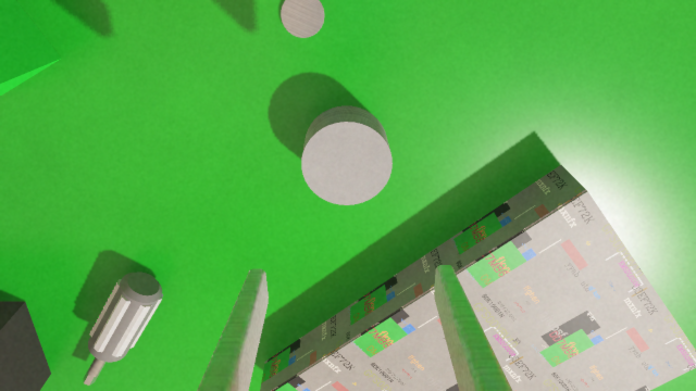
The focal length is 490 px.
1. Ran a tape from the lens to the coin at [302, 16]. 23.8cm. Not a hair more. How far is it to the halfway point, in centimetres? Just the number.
11.9
